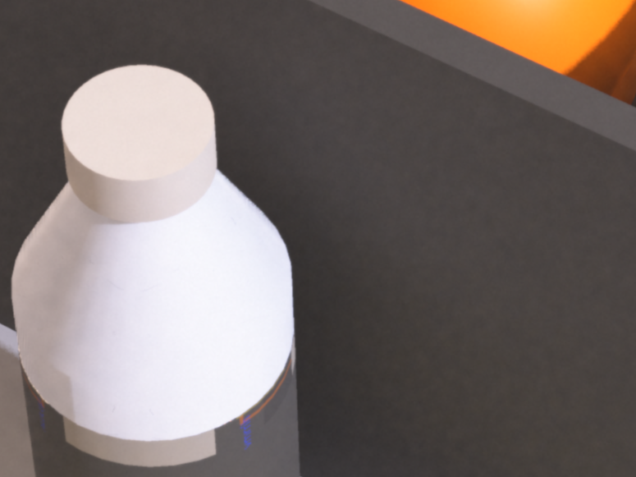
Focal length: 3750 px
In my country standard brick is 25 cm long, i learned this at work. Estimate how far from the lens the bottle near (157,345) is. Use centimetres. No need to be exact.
about 76 cm

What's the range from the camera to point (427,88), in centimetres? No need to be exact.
about 75 cm

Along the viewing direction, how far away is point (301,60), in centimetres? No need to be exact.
about 77 cm

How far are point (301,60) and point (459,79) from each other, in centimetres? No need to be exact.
about 4 cm

